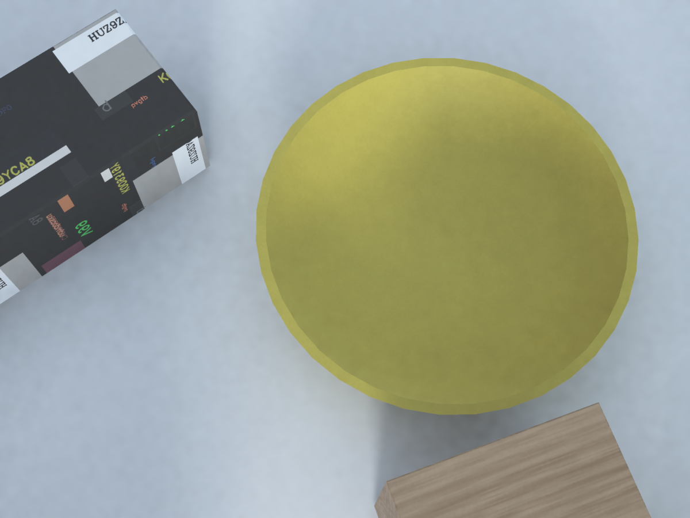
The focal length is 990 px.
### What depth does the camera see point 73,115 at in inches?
11.4

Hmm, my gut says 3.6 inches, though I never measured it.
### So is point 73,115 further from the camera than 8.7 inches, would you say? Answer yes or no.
yes

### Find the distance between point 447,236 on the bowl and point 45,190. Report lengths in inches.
4.9

